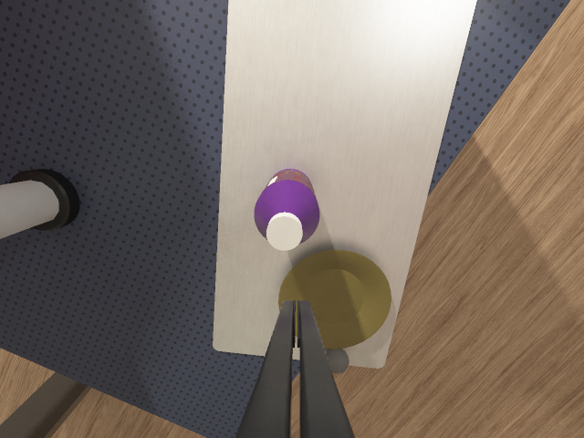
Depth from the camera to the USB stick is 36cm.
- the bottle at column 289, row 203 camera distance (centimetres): 25.9
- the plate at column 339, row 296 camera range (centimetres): 45.8
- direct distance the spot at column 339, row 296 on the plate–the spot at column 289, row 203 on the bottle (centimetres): 25.5
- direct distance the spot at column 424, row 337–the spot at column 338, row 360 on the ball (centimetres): 100.6
